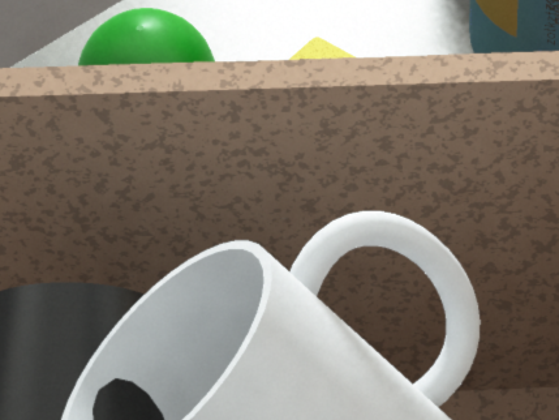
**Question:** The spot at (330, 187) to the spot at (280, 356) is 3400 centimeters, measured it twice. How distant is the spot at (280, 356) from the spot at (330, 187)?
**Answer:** Roughly 14.5 centimeters. The 3400 centimeters figure must have the wrong number or unit.

